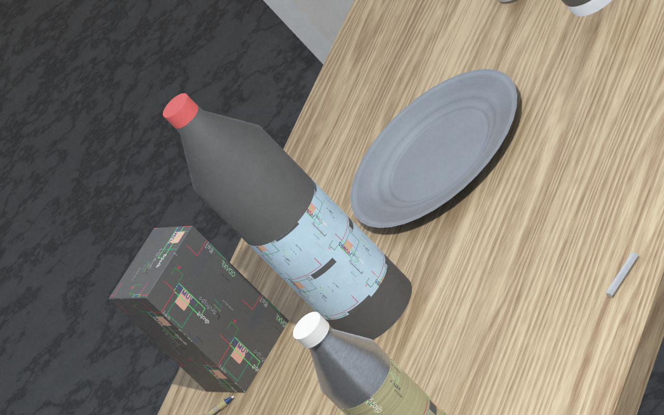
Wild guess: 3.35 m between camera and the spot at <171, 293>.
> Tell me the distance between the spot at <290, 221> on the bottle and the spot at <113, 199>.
~2.81 m
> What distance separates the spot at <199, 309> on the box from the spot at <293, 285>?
~0.13 m
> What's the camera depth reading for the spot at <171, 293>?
~2.6 m
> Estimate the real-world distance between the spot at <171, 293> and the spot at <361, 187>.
~0.27 m
